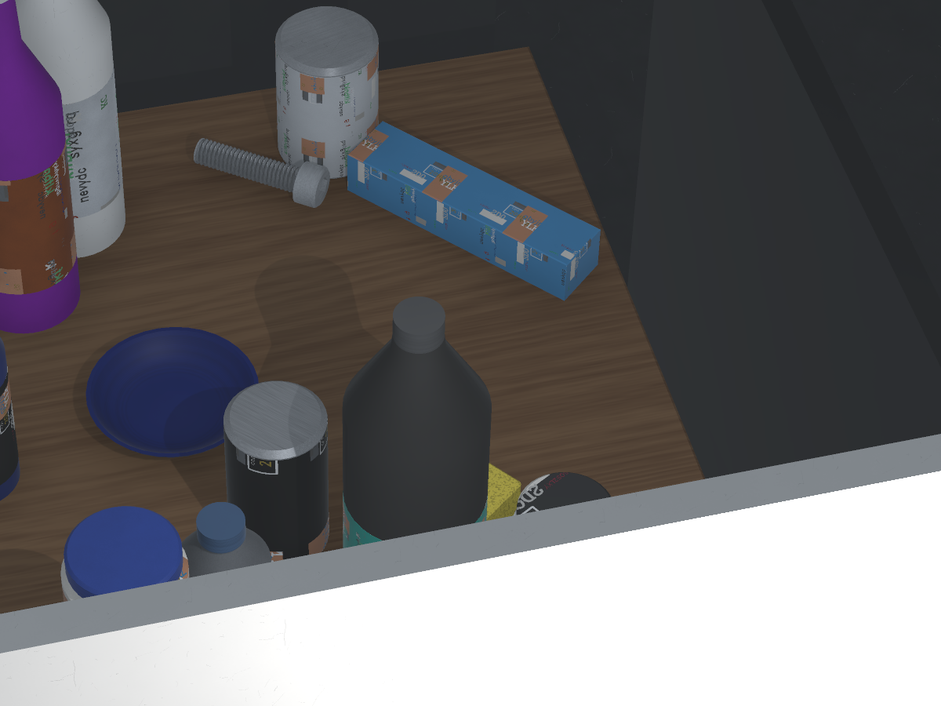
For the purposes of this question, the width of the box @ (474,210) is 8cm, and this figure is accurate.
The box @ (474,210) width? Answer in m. 0.08 m
